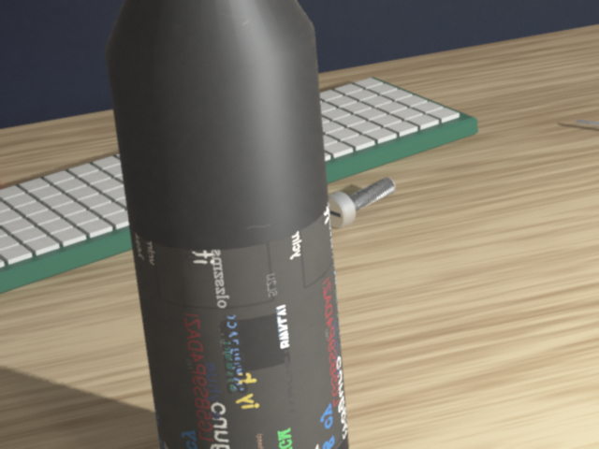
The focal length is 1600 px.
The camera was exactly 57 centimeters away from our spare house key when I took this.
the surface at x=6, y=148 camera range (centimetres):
123
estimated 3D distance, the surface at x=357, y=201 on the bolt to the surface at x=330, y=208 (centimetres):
1.9
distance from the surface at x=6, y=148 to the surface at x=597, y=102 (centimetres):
45.2
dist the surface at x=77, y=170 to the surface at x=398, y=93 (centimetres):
25.6
